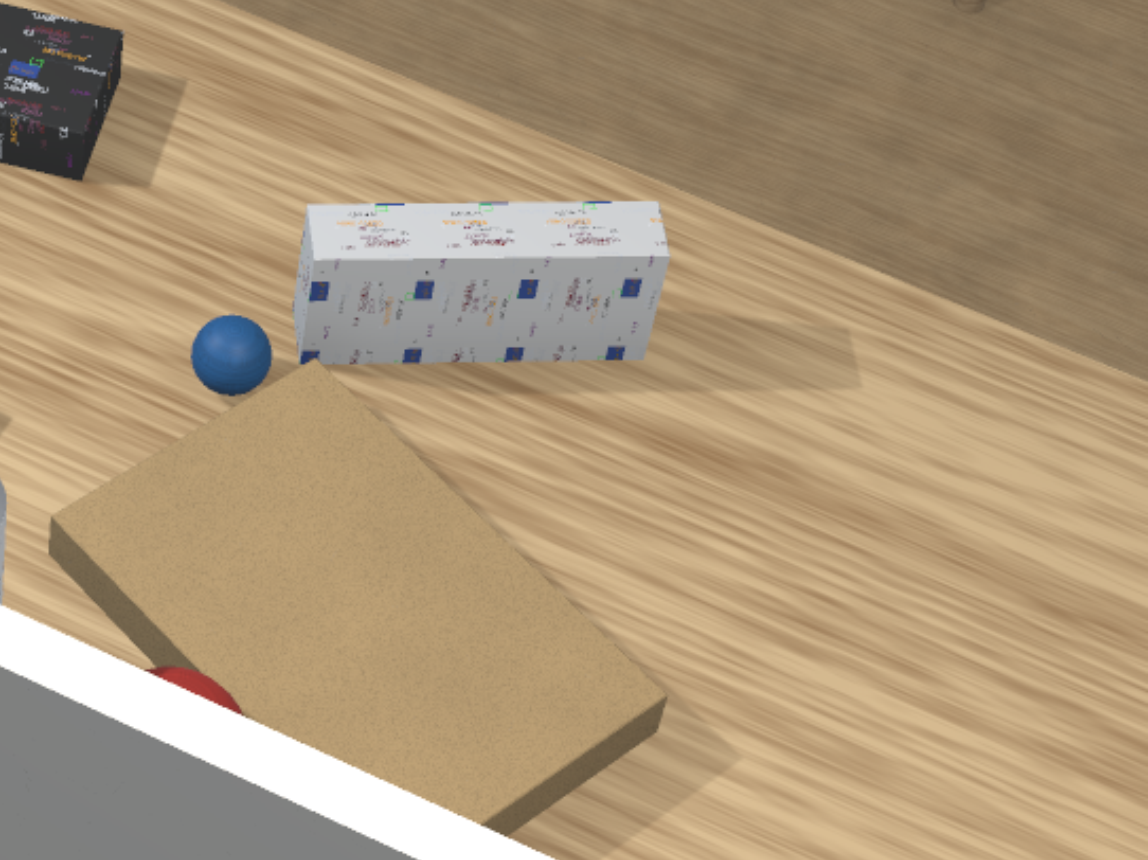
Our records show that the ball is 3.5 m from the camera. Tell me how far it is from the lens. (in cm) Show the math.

Depth = 350.0 cm, as given
So the depth is 350.0 cm.
